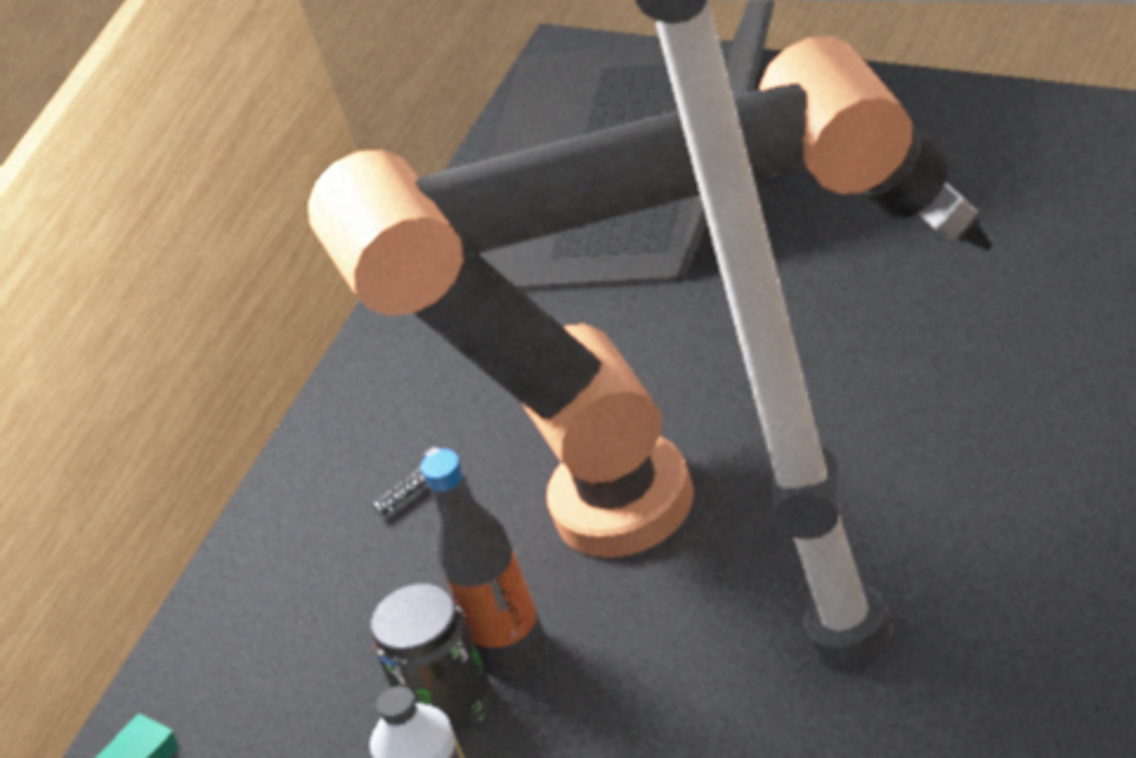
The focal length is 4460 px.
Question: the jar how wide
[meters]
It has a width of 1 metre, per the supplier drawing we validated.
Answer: It looks closer to 0.07 metres, so I'd double-check that 1 metre.

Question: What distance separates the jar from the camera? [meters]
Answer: Close to 3.64 metres.

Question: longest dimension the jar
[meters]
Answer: It's about 0.13 metres long.

